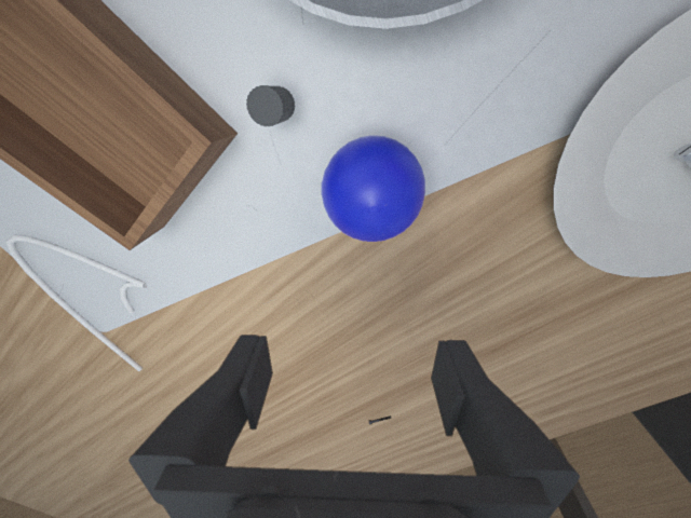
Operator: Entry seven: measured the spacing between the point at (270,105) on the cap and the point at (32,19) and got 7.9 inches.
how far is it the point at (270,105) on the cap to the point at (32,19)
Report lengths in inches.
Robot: 7.9
